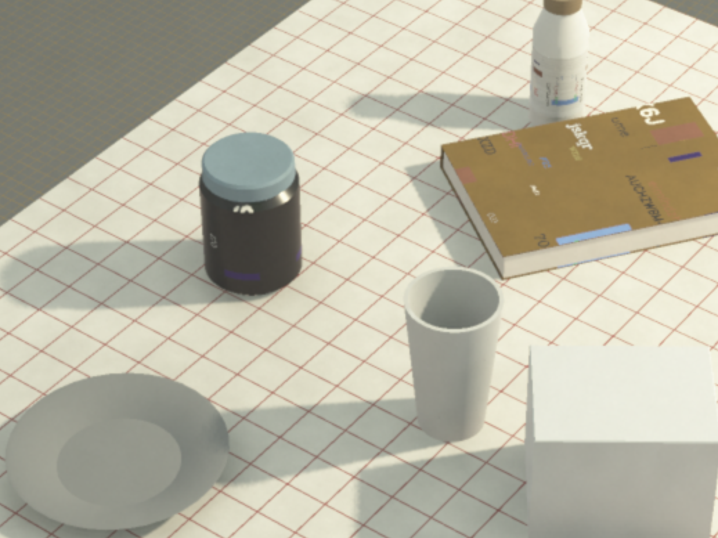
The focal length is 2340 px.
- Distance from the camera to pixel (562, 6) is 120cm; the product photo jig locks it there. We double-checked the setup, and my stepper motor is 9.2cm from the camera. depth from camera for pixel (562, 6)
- 120cm
